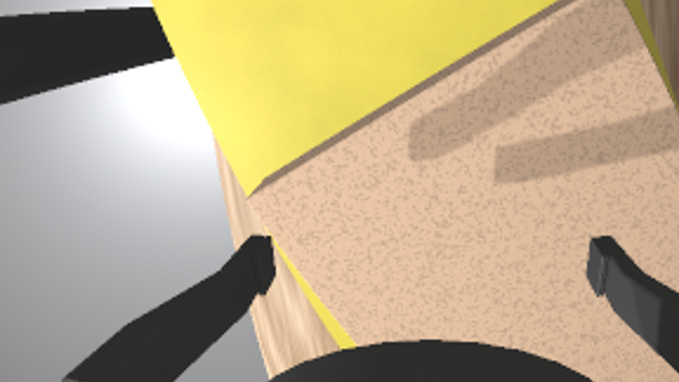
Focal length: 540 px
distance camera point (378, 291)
The camera is 23.6 cm from point (378, 291).
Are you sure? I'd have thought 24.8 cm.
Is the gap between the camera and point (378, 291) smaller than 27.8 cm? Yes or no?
Yes.
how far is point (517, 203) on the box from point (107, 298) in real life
Roughly 144.6 cm in a straight line.
